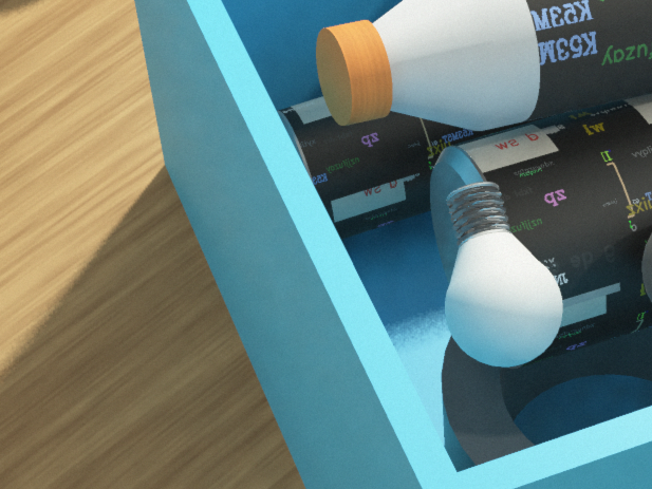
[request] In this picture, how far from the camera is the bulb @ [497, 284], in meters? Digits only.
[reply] 0.609
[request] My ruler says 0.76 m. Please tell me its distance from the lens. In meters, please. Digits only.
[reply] 0.76
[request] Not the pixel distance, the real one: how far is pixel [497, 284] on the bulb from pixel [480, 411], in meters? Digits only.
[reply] 0.108
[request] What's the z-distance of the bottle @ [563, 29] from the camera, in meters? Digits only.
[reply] 0.782
